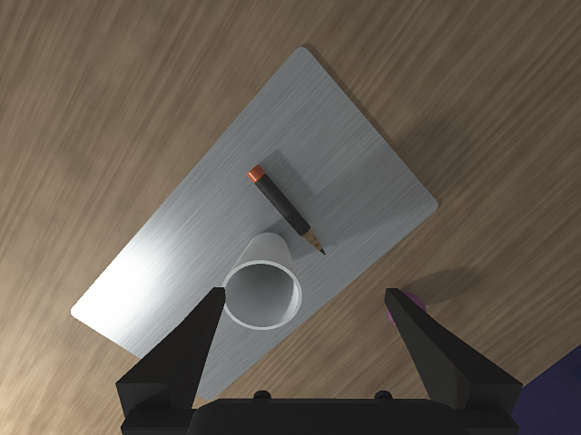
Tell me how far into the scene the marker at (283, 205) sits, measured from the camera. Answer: 0.251 m
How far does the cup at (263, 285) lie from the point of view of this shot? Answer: 0.257 m
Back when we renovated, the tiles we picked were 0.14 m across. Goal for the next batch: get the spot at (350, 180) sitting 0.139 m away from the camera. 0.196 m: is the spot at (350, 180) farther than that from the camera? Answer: yep
